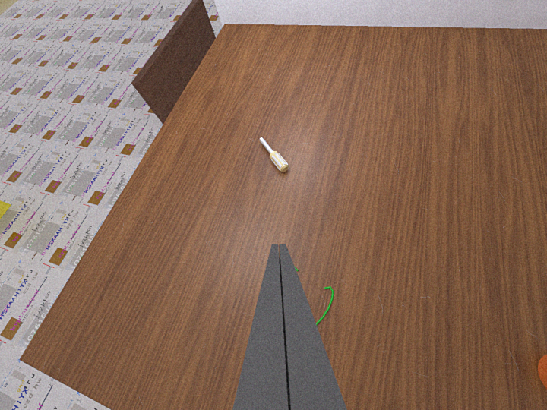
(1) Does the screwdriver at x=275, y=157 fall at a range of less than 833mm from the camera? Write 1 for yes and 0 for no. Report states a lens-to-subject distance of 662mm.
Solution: 1
